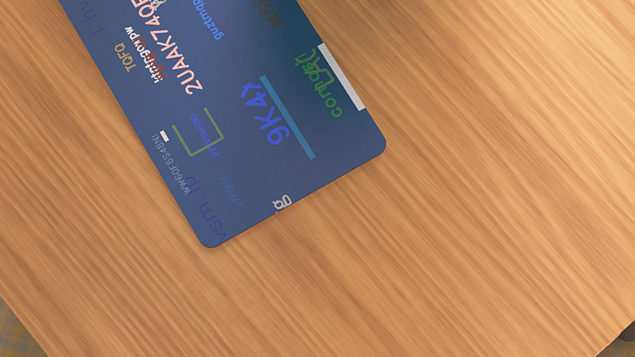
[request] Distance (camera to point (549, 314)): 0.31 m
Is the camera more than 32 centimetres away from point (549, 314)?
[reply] no
